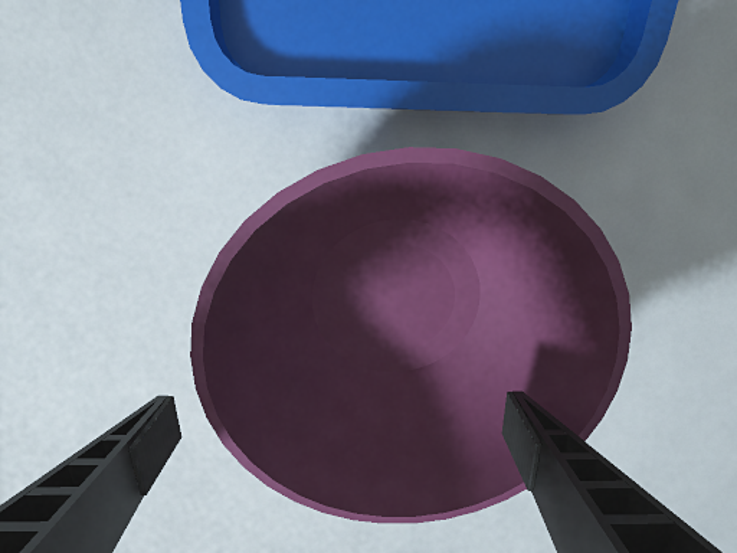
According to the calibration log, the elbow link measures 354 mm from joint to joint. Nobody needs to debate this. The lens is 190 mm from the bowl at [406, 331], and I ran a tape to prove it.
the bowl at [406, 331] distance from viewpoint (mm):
190
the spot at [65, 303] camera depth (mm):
184
